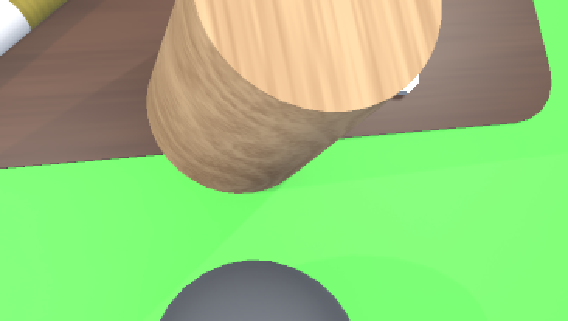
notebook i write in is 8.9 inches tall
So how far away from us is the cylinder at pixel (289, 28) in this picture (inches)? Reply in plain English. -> That's 4.4 inches.
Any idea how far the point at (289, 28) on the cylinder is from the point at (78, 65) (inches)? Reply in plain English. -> roughly 2.7 inches
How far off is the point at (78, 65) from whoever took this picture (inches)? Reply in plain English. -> 6.4 inches from the camera.
